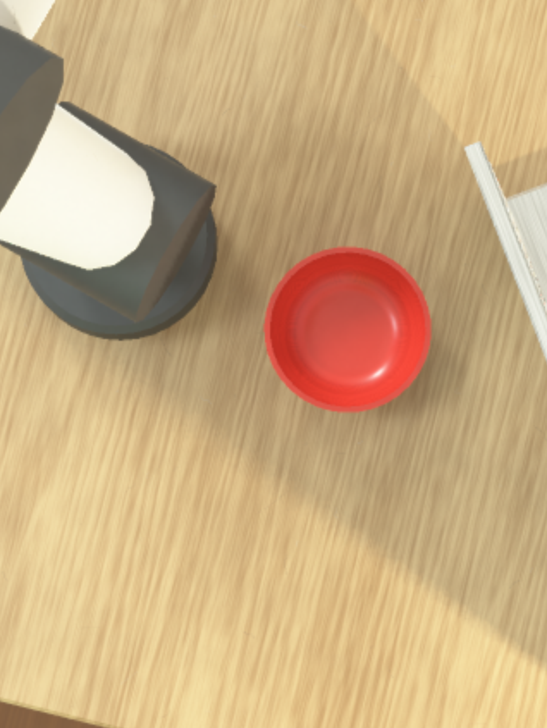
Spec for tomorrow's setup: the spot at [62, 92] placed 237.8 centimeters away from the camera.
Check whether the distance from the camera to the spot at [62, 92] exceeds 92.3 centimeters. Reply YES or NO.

YES

